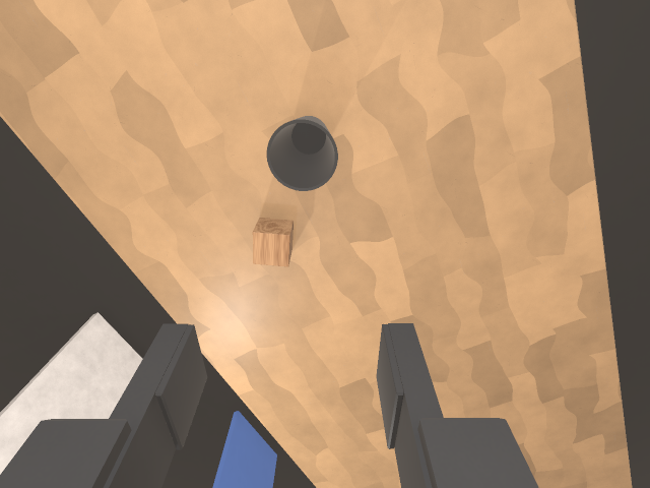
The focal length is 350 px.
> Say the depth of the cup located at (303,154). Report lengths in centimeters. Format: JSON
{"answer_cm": 41.7}
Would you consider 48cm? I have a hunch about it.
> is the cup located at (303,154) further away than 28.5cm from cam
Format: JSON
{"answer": true}
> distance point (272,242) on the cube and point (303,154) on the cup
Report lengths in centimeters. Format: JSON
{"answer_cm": 11.4}
